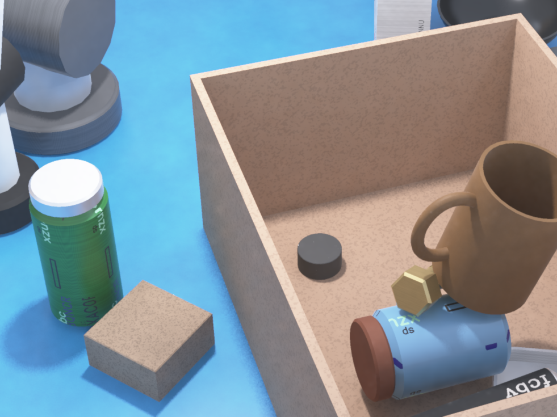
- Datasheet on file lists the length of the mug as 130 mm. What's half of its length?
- 65 mm
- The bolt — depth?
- 924 mm
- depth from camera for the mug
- 881 mm
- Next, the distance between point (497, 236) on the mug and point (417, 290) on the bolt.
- 82 mm
